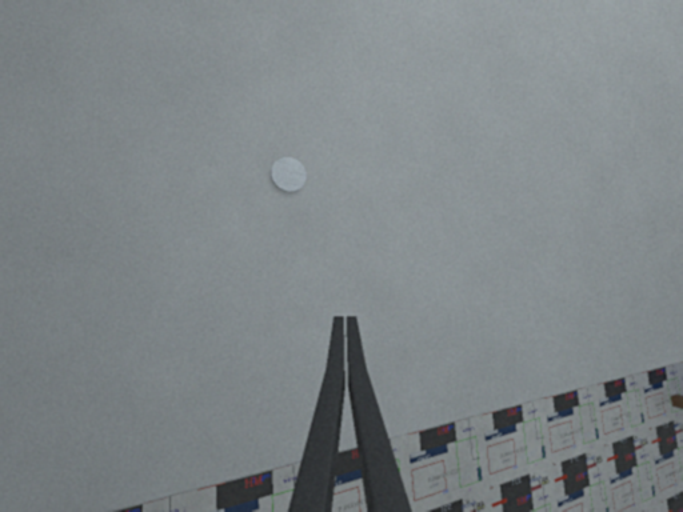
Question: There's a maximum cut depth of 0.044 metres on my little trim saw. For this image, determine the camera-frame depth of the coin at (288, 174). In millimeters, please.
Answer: 217 mm.

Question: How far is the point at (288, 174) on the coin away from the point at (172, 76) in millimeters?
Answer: 91 mm.

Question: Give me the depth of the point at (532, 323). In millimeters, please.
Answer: 281 mm.

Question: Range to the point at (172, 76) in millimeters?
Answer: 200 mm.

